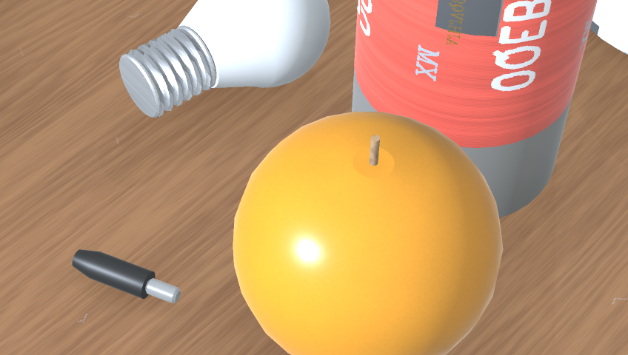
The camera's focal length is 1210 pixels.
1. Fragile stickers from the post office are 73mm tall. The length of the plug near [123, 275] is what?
about 39mm
